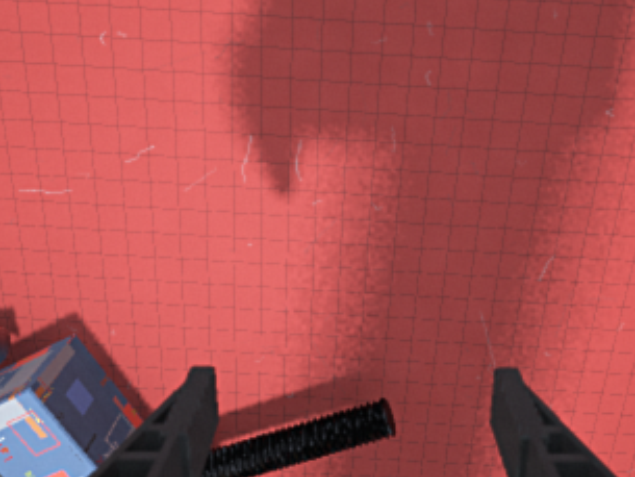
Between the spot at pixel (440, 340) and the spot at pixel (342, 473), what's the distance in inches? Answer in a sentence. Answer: The vector from the spot at pixel (440, 340) to the spot at pixel (342, 473) has a length of 3.3 inches.
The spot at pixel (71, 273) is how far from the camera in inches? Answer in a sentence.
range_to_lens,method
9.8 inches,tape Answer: The spot at pixel (71, 273) has a depth from the camera of 9.8 inches.
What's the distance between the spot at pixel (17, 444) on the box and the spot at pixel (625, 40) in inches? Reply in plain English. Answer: Straight-line distance, the spot at pixel (17, 444) on the box to the spot at pixel (625, 40): 10.6 inches.
